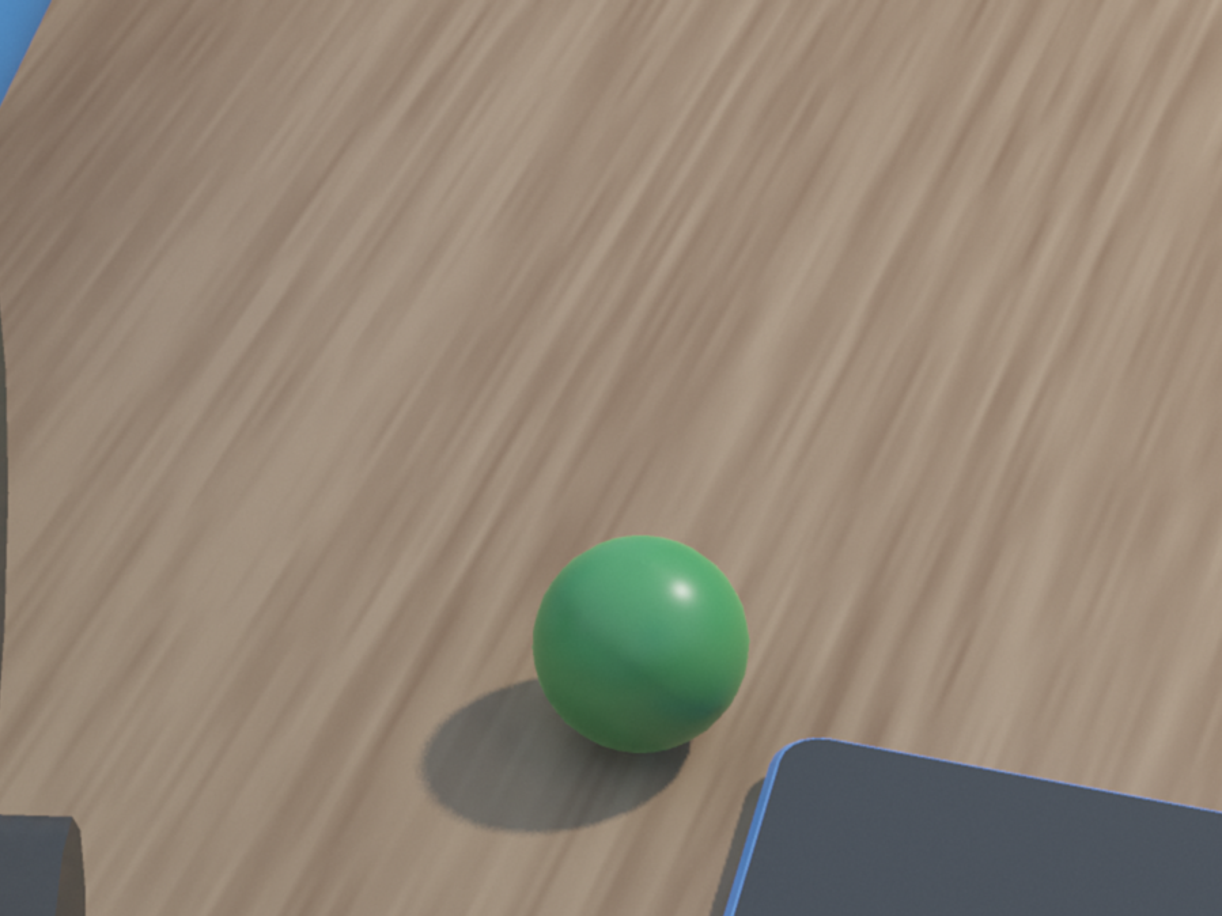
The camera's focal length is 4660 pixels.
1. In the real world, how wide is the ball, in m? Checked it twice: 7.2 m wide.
Roughly 0.042 m. The 7.2 m figure must have the wrong number or unit.
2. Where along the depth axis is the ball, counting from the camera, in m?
It's about 0.899 m away.
